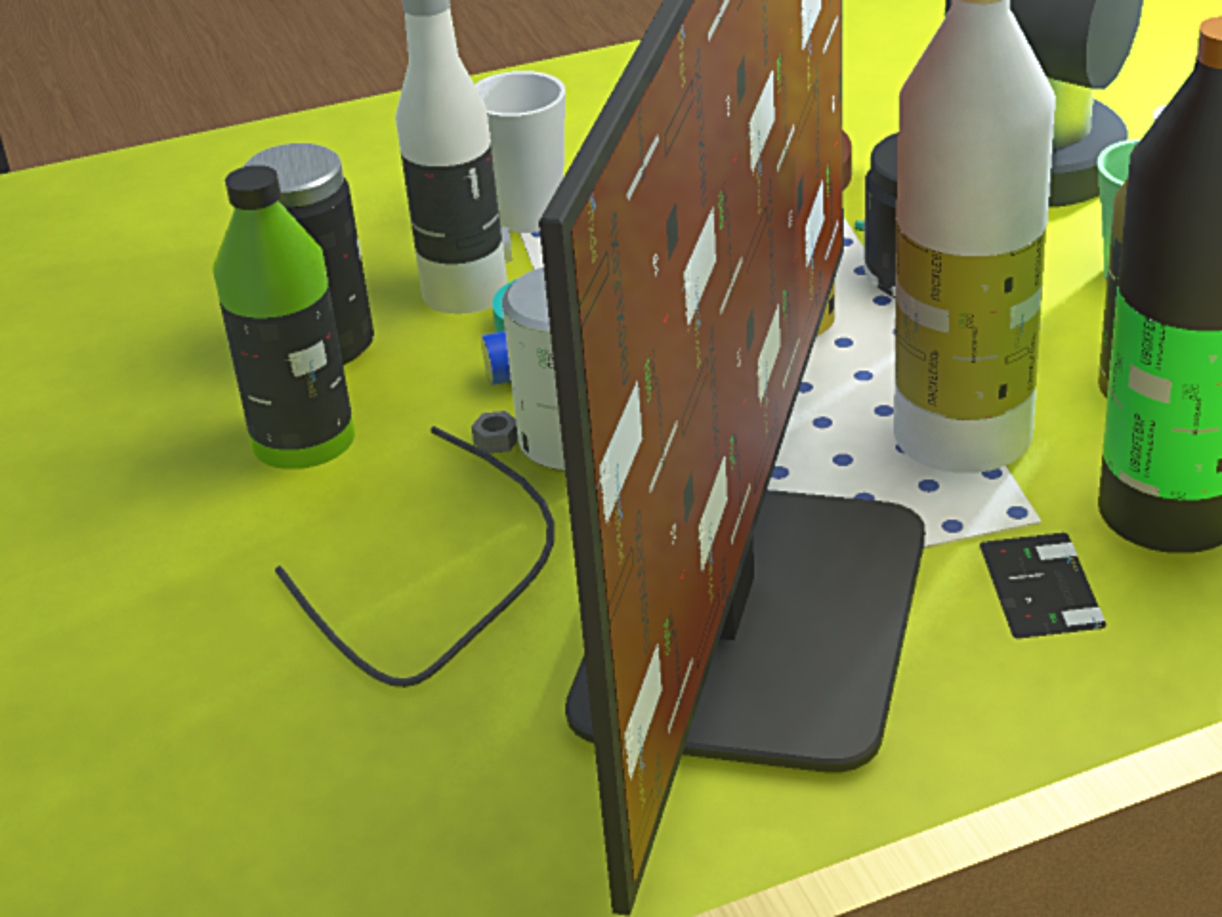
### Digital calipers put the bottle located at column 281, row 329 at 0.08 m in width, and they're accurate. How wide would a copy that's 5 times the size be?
0.4 m

